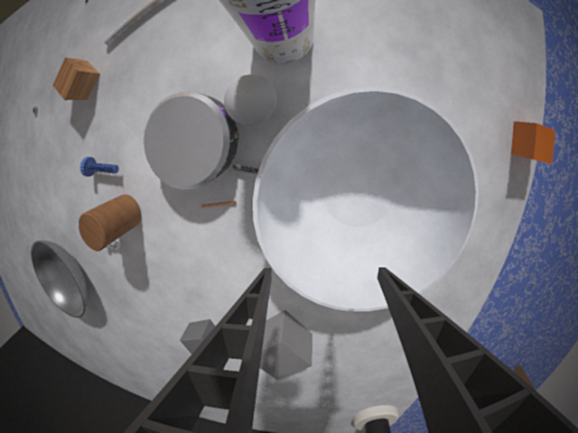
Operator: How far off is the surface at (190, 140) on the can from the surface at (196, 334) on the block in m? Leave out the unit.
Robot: 0.227
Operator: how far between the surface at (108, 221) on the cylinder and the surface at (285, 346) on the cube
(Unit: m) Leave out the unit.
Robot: 0.217
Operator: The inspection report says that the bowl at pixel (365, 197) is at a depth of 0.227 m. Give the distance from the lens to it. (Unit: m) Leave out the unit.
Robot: 0.227
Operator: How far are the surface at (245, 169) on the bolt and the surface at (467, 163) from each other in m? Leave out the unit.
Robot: 0.186
